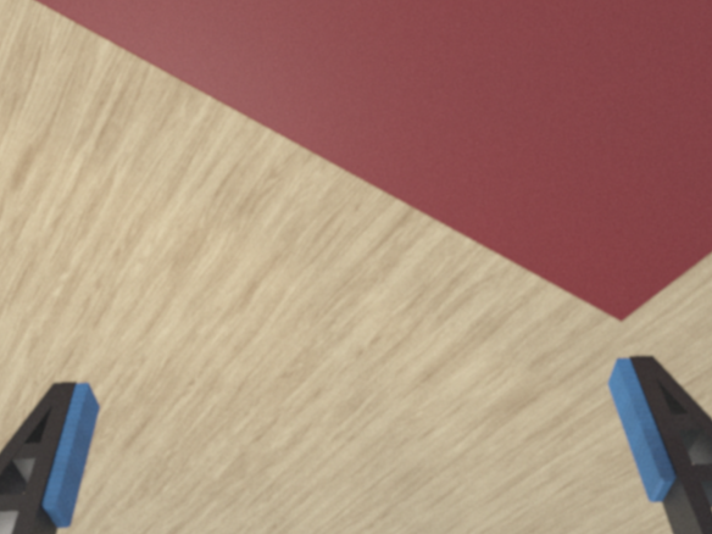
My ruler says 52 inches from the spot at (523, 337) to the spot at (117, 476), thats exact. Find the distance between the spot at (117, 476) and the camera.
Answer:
~89.2 inches
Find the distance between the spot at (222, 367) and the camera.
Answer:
~76.3 inches
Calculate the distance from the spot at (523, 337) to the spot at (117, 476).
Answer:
52 inches
